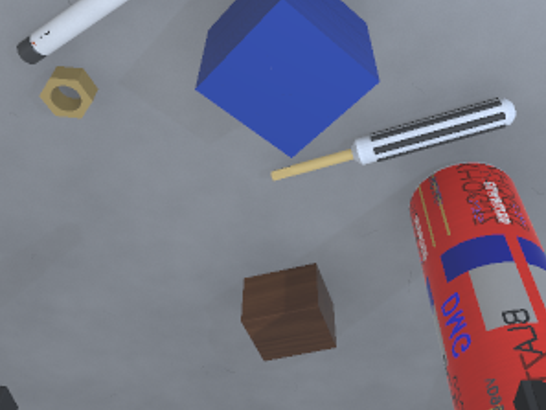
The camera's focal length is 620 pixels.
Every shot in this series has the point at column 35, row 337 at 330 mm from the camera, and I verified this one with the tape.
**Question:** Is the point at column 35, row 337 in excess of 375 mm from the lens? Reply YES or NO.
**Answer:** NO

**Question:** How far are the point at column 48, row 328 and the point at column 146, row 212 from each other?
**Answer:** I get 101 mm.

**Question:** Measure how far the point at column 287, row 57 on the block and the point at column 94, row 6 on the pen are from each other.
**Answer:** I get 69 mm.

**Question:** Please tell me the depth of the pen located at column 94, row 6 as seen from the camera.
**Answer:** 195 mm.

